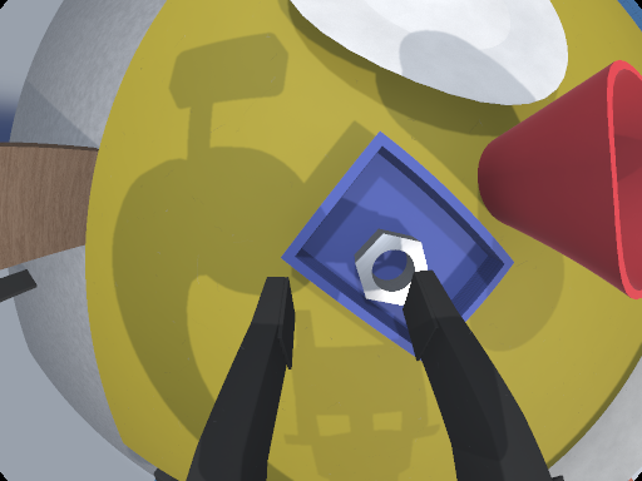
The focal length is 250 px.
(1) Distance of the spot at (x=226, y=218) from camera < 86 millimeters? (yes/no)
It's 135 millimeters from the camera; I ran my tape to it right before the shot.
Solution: No.
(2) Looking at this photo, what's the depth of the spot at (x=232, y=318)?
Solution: 147 millimeters.
